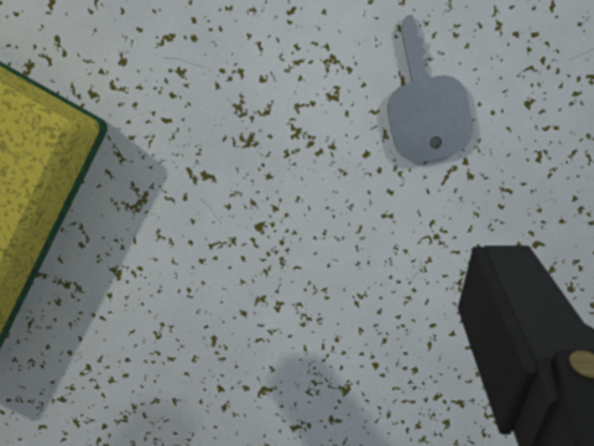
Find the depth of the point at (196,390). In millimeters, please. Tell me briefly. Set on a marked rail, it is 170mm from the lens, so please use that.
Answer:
Seen from the camera, the point at (196,390) lies at a depth of 170mm.
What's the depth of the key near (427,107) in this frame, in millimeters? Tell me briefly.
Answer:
The distance between the lens and the key near (427,107) is 148mm.
